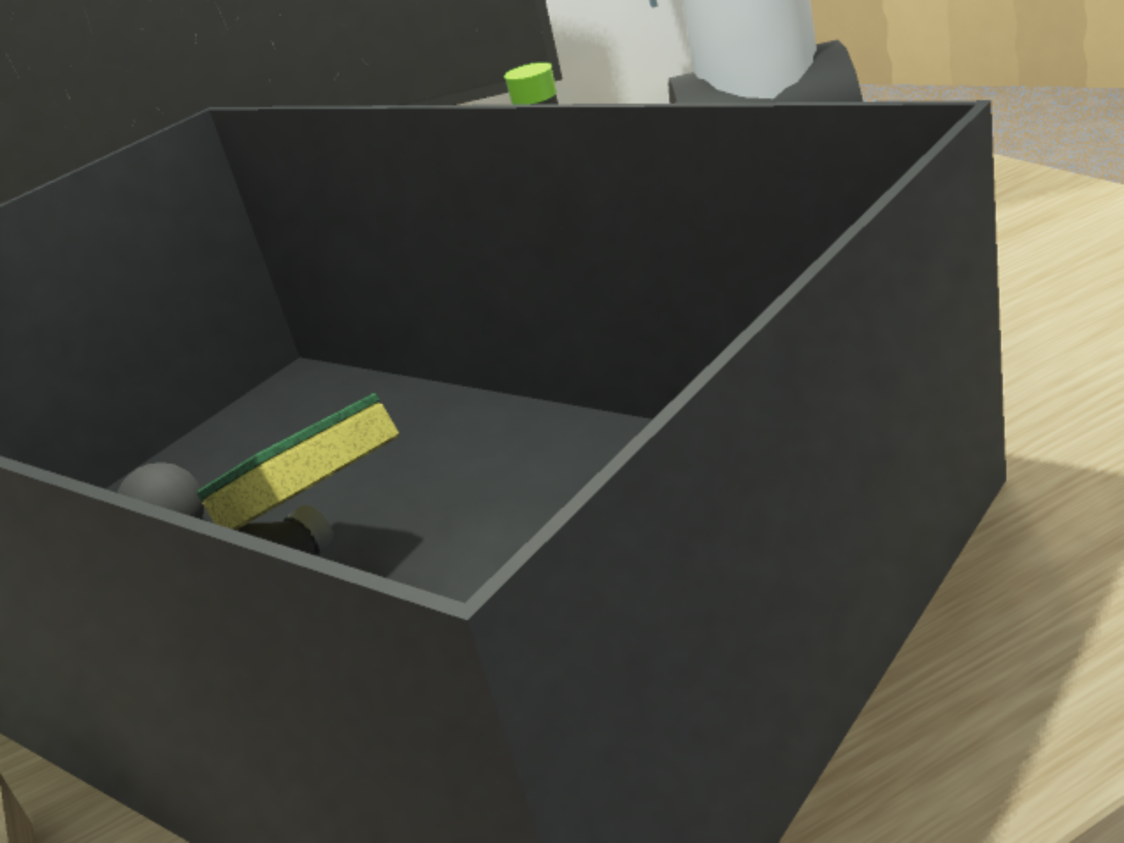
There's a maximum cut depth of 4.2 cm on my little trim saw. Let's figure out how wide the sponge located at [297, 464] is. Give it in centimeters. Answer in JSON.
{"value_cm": 2.9}
